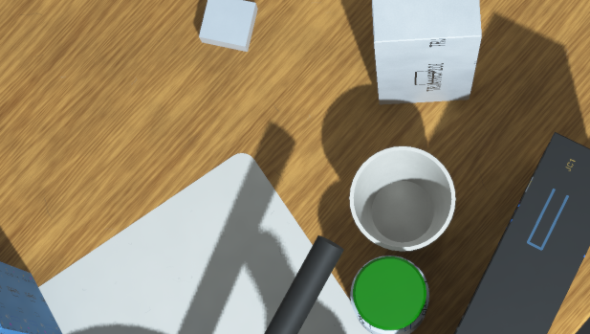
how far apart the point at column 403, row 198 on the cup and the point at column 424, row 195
1.7 cm
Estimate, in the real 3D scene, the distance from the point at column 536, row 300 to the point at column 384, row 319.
12.1 cm
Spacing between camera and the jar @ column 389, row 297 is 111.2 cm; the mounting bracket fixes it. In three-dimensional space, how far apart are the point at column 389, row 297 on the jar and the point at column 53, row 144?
31.5 cm
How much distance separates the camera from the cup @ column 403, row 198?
121.6 cm
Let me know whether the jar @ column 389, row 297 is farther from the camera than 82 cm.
yes
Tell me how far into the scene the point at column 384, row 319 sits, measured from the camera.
111 cm
